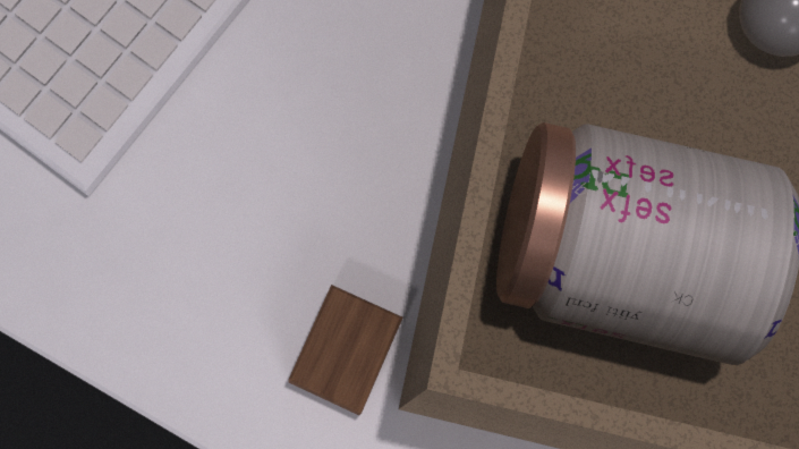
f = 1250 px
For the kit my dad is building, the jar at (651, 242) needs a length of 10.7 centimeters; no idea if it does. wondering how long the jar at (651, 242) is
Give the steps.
Distance from the camera: about 52.8 cm
Edges: (508, 210), (795, 275)
Span in the image = sqrt((795 - 508)^2 + (275 - 210)^2) = 294 px
True span = distance from the camera * span in the image / focal length = 52.8 * 294 / 1250 = 12.4 cm
